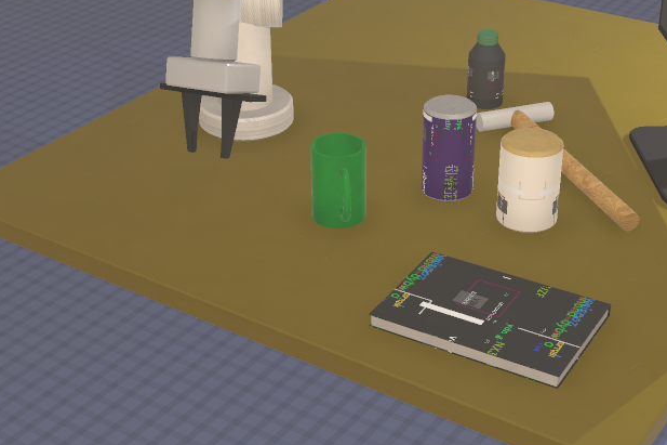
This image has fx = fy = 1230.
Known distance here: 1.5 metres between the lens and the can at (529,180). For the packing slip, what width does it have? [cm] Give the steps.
Distance from the camera = 150.0 cm, as given
Endpoints: (499, 178), (559, 183)
Apparent size = √((559 - 499)² + (183 - 178)²) = 60 px
Actual size = distance from the camera × apparent size / focal length = 150.0 × 60 / 1230 = 7.3 cm
